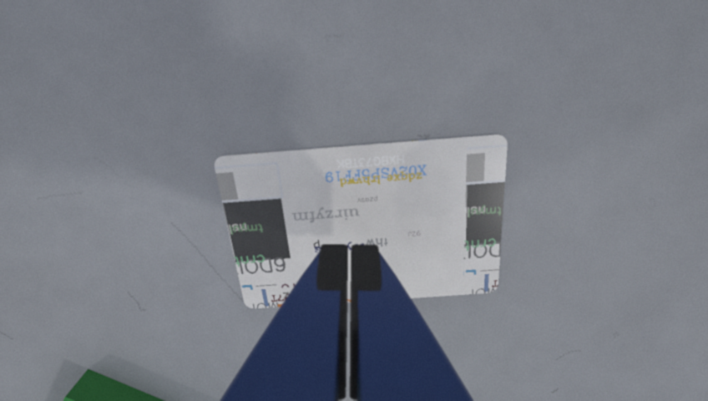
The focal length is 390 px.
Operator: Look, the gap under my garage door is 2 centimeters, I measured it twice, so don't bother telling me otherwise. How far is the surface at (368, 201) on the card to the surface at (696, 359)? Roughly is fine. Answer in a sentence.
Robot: As the crow flies, the surface at (368, 201) on the card to the surface at (696, 359) is 14 centimeters.
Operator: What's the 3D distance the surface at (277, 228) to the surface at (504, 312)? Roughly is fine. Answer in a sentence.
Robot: Going straight from the surface at (277, 228) to the surface at (504, 312) covers 8 centimeters.
